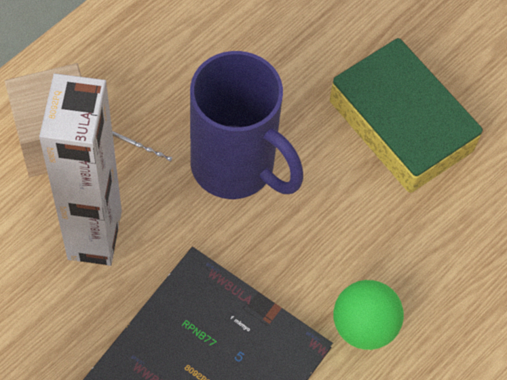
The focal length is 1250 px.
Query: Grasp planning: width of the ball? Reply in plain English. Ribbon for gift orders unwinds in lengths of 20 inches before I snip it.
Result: Roughly 2 inches.
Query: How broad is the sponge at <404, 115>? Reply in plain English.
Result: I'd say 3 inches.
